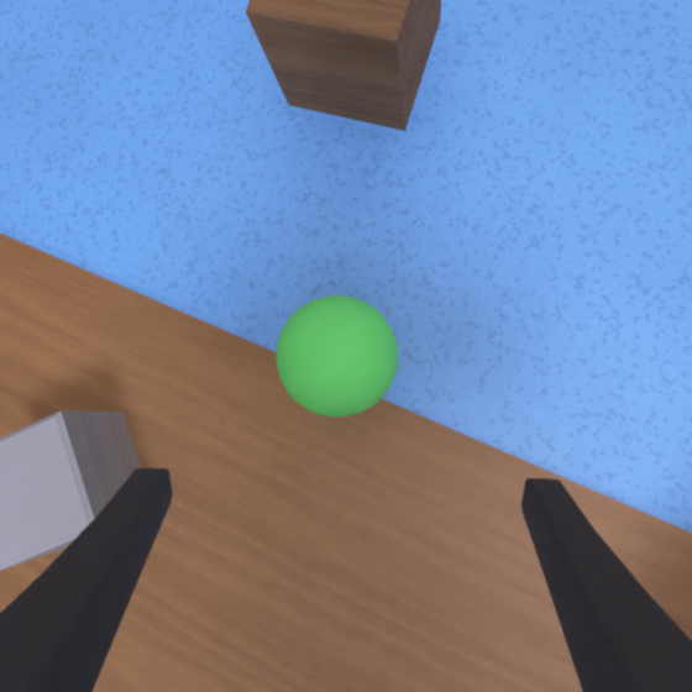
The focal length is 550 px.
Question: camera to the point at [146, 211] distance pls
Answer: The z-distance from the camera to the point at [146, 211] is 22.4 cm.

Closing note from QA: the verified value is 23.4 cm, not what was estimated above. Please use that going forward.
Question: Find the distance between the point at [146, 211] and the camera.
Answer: The point at [146, 211] is at a depth of 23.4 cm.

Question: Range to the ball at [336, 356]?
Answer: Along the camera's viewing axis, the ball at [336, 356] is 16.9 cm out.

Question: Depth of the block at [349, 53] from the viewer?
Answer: In camera coordinates, the block at [349, 53] has a depth of 18.1 cm.

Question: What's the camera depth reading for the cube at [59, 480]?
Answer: In camera coordinates, the cube at [59, 480] has a depth of 17.9 cm.

